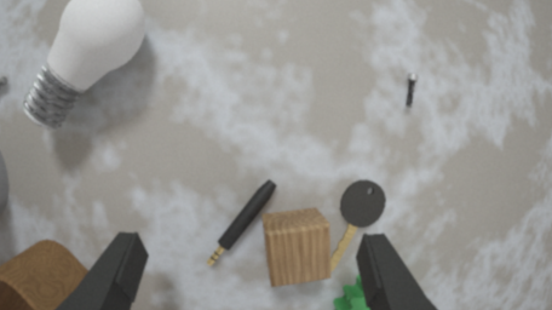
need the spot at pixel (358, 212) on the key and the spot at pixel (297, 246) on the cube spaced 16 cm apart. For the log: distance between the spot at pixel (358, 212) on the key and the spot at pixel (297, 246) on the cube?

4.7 cm

